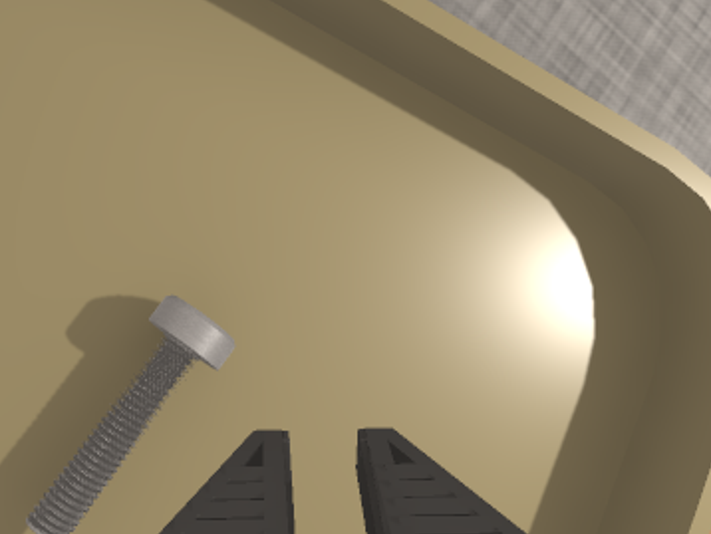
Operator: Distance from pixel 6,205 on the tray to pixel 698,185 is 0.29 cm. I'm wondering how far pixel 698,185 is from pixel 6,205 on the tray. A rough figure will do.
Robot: 0.29 cm can't be right. It looks like about 19 cm.
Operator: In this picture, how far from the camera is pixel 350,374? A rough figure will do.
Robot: 24 cm.
